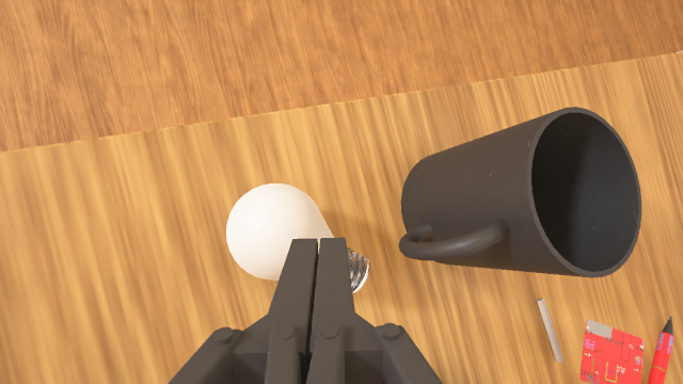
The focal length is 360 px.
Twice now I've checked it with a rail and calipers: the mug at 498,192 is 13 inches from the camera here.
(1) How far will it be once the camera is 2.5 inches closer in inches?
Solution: 10.5 inches
